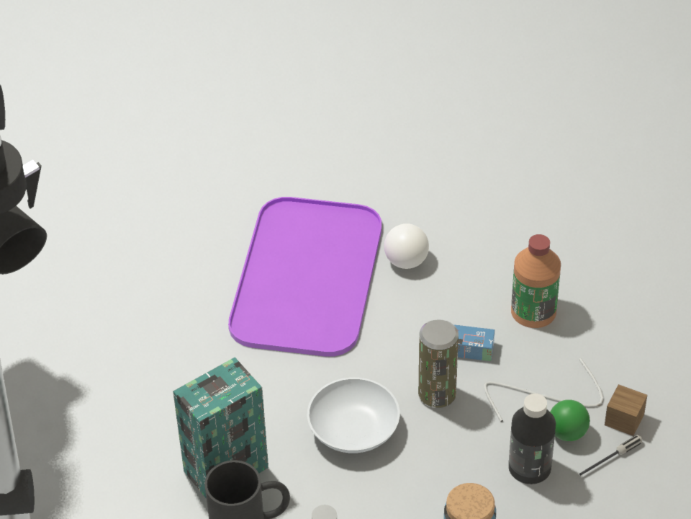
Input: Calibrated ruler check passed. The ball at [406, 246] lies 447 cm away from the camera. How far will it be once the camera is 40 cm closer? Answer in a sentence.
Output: That would be 407 cm.
